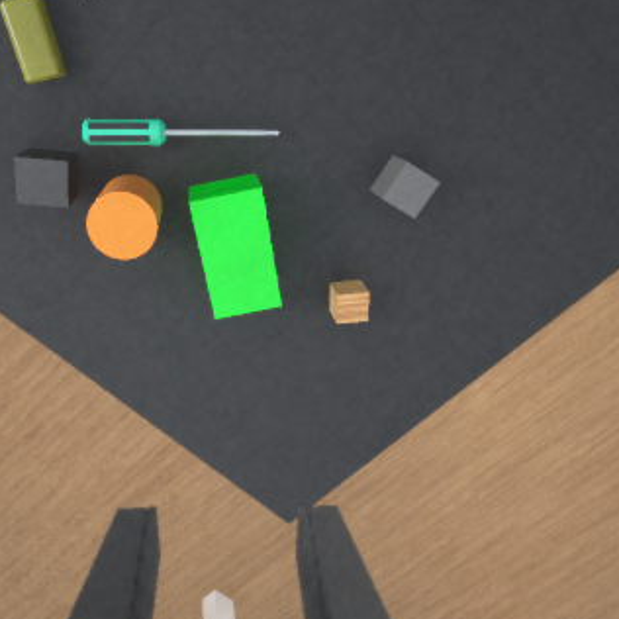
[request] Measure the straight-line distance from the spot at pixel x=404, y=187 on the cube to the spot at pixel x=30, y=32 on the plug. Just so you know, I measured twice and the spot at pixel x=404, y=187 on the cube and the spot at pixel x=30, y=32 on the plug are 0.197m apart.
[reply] 0.197m.
